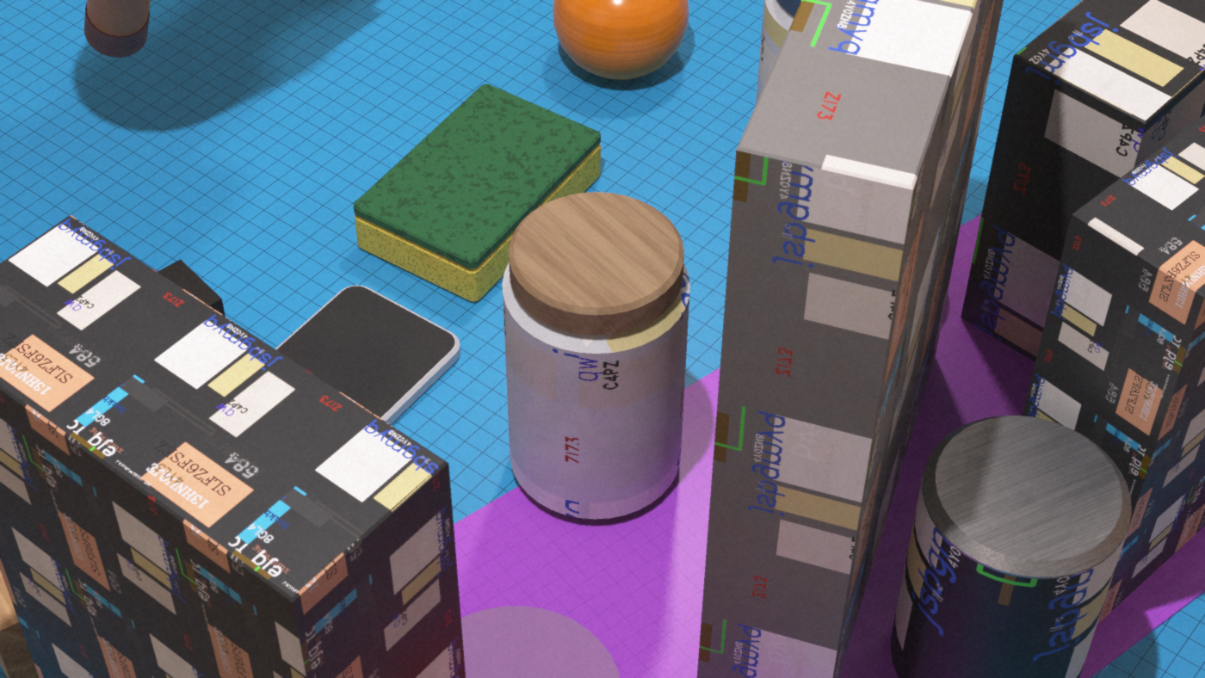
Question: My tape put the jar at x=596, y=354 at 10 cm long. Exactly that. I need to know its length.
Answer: 10 cm

